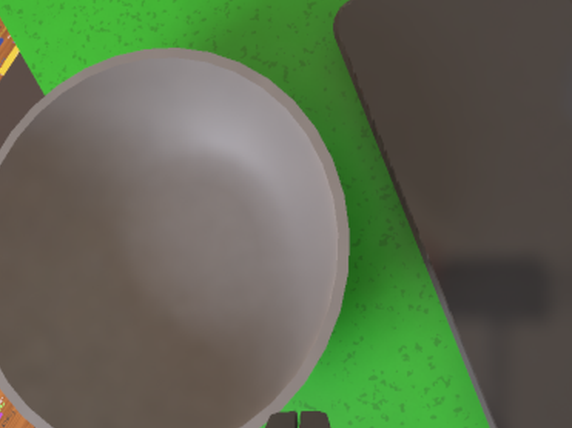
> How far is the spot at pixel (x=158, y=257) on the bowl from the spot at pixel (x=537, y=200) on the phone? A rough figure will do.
Just about 12 centimeters.
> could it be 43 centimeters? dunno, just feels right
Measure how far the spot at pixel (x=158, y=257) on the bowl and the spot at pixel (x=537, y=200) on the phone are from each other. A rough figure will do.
approx 12 centimeters
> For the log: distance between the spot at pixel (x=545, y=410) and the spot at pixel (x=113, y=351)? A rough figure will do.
Approximately 13 centimeters.
